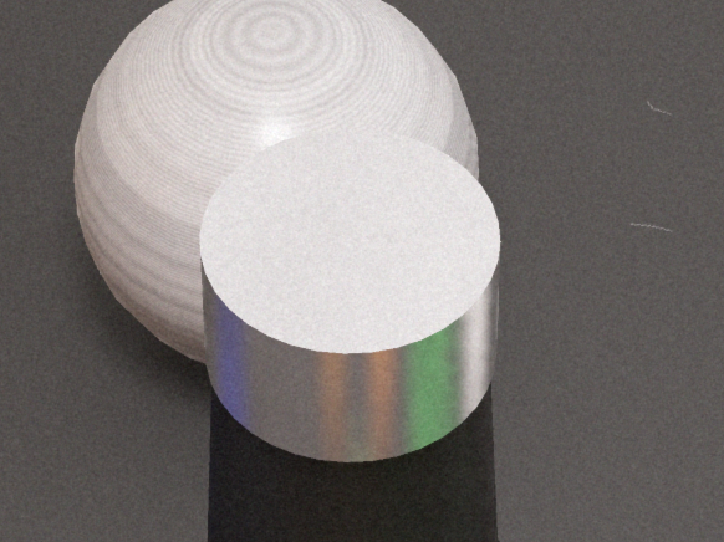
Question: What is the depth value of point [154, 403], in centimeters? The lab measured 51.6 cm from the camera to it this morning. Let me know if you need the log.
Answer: 51.6cm

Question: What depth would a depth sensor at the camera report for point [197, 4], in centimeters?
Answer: 49.7cm

